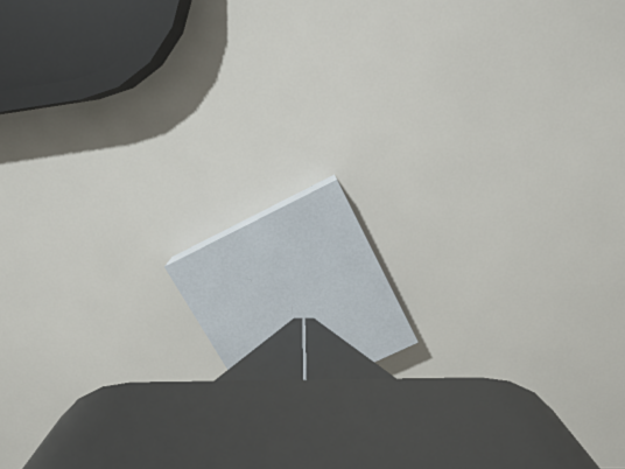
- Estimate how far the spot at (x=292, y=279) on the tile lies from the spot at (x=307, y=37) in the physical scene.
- 2.8 in
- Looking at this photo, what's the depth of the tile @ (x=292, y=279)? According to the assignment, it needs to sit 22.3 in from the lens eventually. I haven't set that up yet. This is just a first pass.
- 5.7 in
